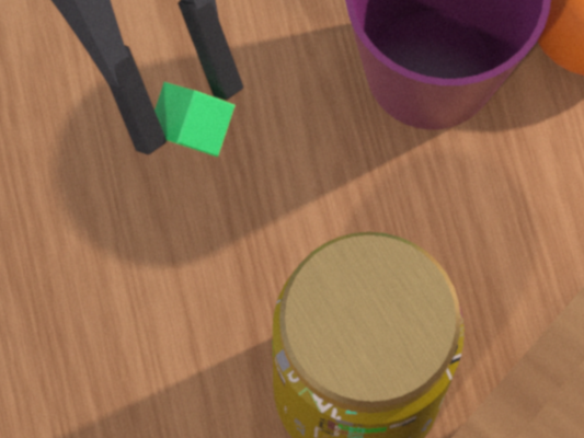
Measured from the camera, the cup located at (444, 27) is 883 millimetres away.
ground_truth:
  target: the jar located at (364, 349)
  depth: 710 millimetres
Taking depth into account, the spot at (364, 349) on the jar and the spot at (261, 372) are 137 millimetres apart.
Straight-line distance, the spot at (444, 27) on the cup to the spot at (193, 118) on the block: 261 millimetres.
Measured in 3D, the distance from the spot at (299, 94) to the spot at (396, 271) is 180 millimetres.
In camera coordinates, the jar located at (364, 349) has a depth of 710 millimetres.
